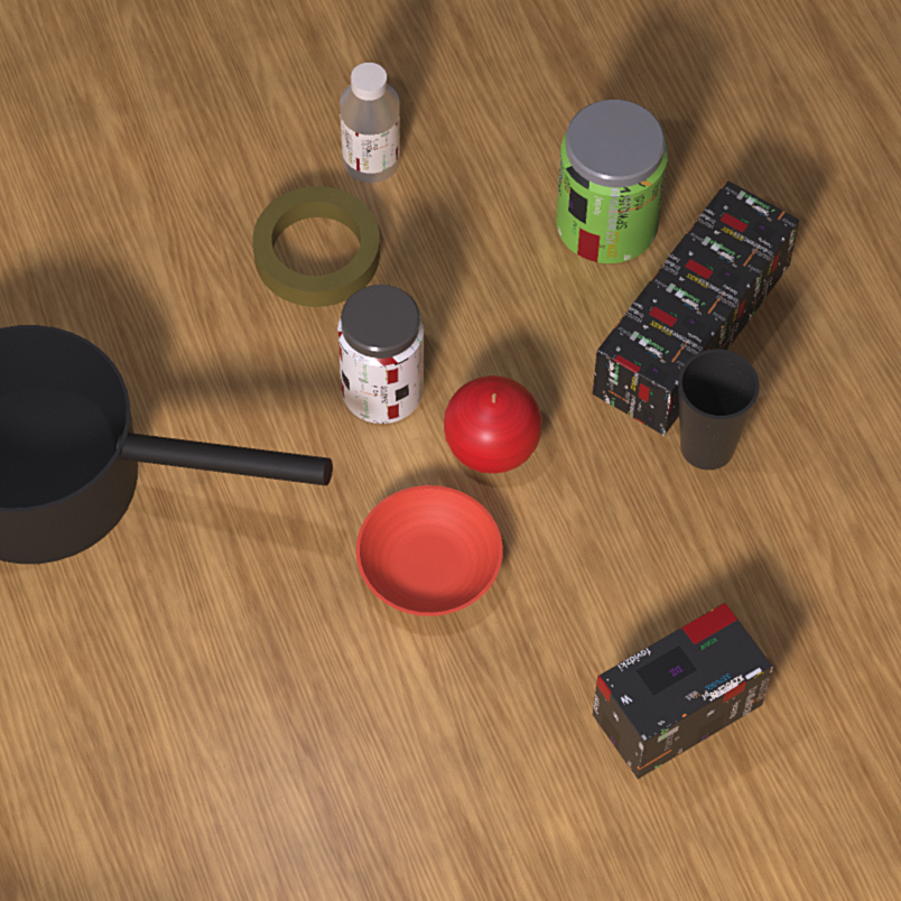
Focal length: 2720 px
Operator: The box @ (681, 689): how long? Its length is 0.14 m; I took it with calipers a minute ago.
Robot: 0.14 m
